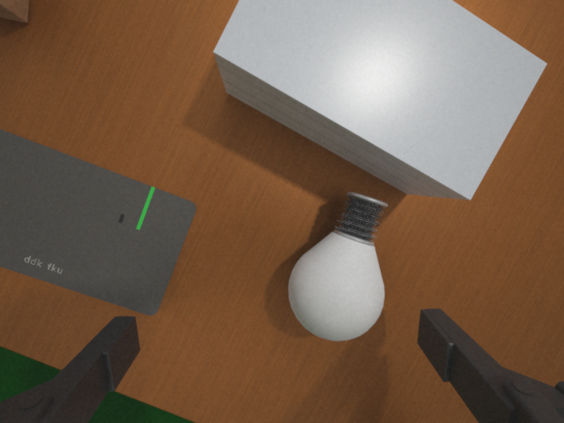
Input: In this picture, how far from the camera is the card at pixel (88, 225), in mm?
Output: 132 millimetres
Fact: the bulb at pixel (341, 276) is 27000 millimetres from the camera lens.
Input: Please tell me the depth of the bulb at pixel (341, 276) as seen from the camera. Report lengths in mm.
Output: Roughly 108 millimetres. The 27000 millimetres figure must have the wrong number or unit.
